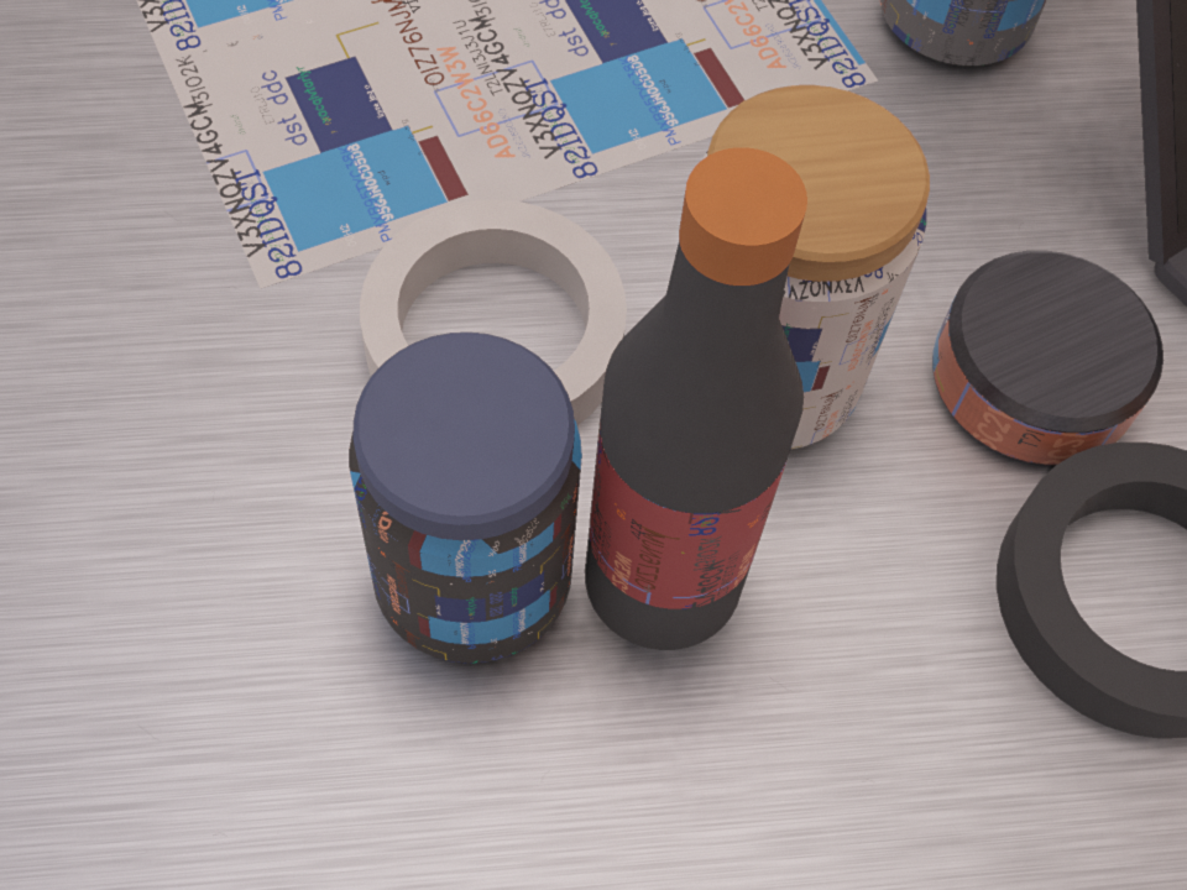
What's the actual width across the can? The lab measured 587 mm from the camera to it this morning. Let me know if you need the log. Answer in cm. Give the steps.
Distance from the camera = 58.7 cm (your figure)
Opposite edges: (949, 309), (1143, 406)
Apparent span = sqrt((1143 - 949)**2 + (406 - 309)**2) = 217 px
Focal length ~ 1510 px
Real span = distance from the camera * apparent span / focal length = 58.7 * 217 / 1510 = 8.4 cm
